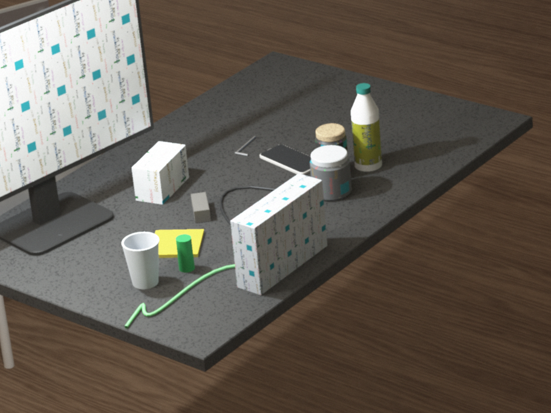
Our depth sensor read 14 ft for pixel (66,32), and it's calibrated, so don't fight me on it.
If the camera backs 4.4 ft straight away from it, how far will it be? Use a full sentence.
That comes to 18.4 ft.
